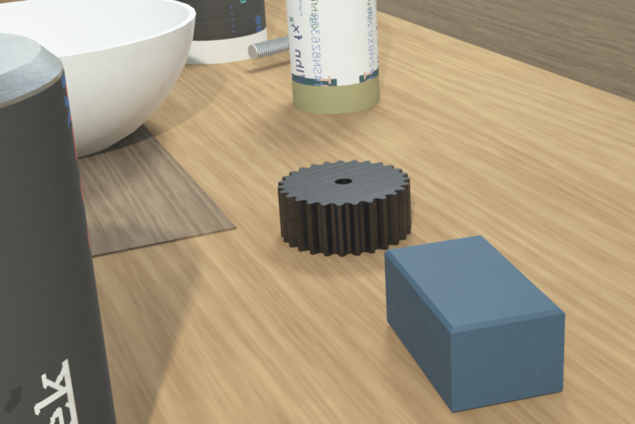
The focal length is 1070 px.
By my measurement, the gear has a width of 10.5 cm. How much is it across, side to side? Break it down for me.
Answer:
Physical size: about 10.5 cm, as given
Answer: 10.5 cm
